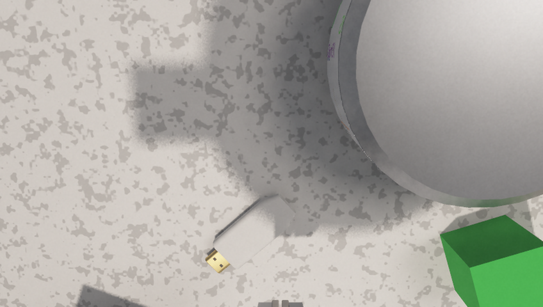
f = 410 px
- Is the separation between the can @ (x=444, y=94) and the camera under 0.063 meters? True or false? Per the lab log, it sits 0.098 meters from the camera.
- False.
